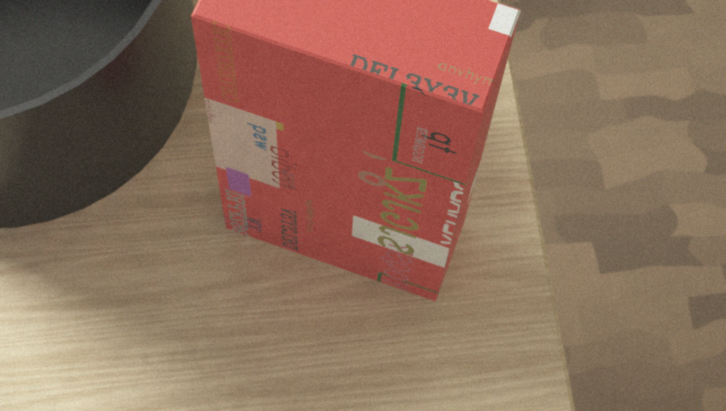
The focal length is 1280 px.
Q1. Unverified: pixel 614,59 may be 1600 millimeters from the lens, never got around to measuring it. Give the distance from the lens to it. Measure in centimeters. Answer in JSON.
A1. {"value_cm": 158.5}

